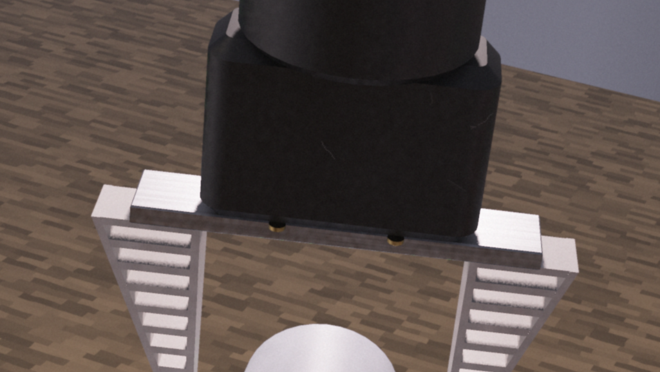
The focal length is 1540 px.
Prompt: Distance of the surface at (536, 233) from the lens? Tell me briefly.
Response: 446 mm from the camera.

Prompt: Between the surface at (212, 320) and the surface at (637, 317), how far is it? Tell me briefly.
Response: Estimated: 953 mm.

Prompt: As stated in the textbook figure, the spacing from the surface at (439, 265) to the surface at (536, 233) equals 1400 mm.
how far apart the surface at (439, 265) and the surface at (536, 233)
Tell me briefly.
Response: The stated value is 1400 mm.

